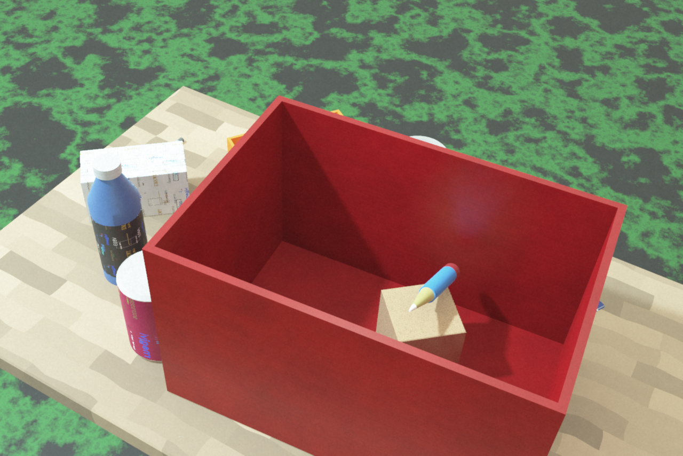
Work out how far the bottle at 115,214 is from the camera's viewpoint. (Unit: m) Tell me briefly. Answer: About 0.889 m from the camera.
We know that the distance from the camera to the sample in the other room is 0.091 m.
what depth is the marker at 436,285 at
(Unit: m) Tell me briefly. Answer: Looks like 0.846 m.
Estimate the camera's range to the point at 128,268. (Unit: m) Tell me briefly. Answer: Around 0.845 m.
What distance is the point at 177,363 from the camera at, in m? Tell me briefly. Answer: About 0.82 m.
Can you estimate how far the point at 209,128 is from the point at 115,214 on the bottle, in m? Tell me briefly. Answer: Roughly 0.336 m in a straight line.
